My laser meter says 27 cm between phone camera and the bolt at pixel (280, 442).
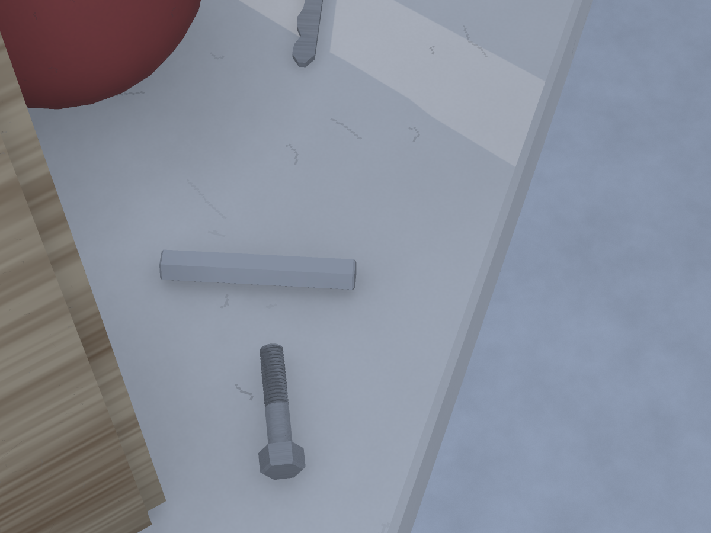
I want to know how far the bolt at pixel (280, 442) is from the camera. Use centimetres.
It's 27 cm away.
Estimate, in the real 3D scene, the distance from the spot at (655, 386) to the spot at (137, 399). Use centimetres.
Straight line: 84.1 cm.
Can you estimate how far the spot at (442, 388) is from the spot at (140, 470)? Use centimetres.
It comes to 6.1 cm.
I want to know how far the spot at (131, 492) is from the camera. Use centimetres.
The depth is 25.6 cm.
